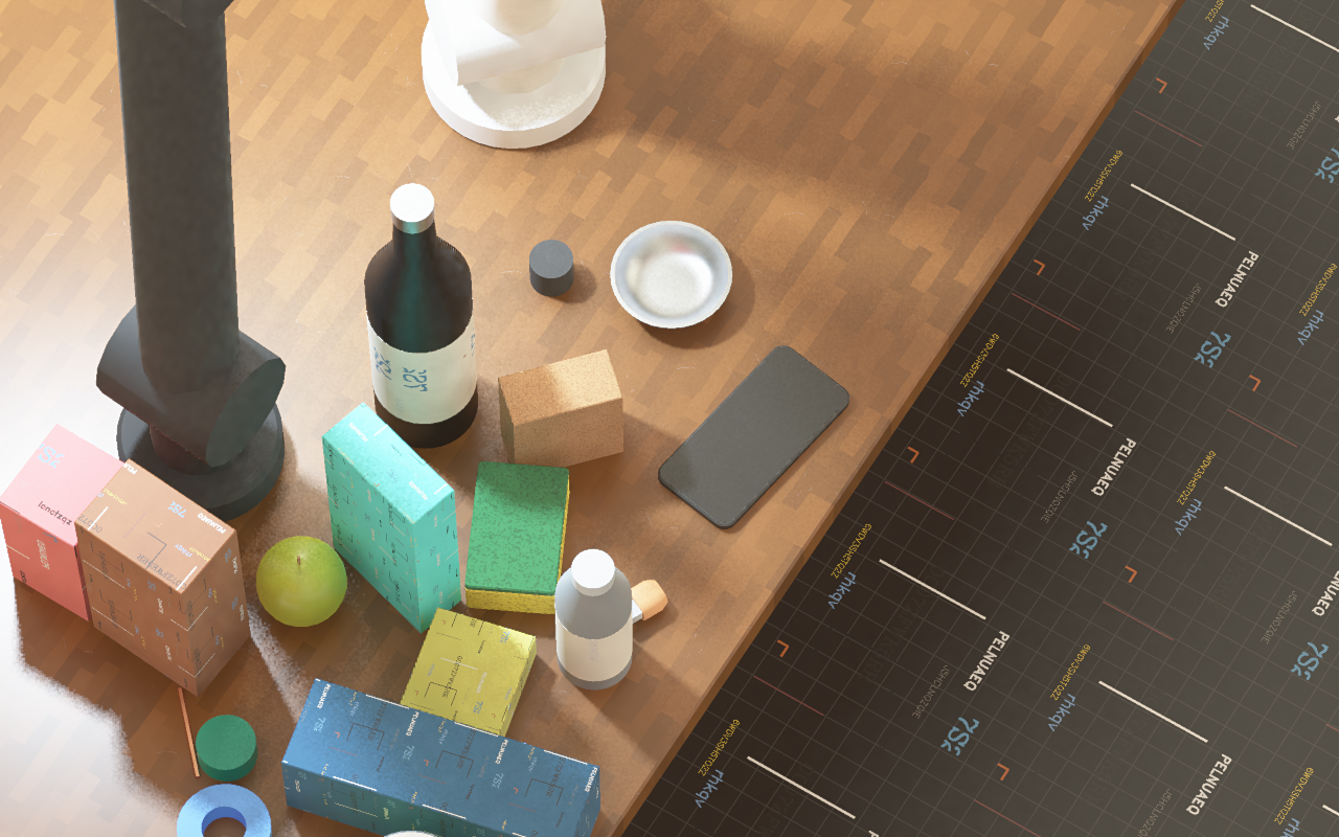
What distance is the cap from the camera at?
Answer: 14.7 ft
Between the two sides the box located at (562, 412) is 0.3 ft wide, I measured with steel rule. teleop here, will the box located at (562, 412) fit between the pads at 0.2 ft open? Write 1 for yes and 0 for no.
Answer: 0
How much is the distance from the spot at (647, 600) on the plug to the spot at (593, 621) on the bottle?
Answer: 0.4 ft
